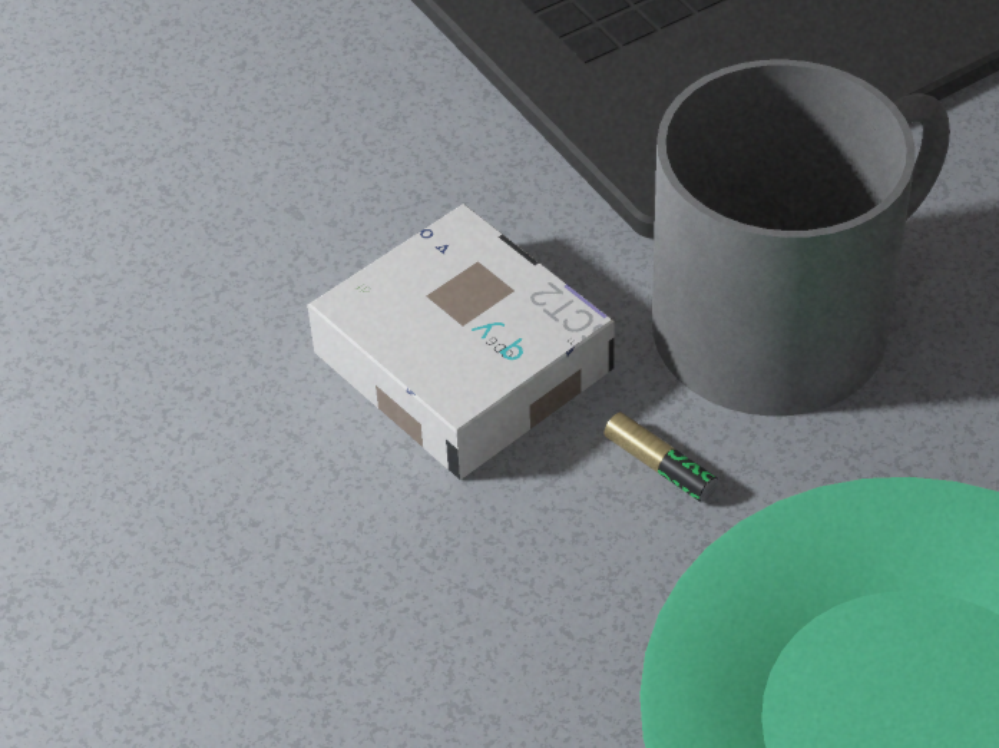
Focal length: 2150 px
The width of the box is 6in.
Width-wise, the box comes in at 6in.
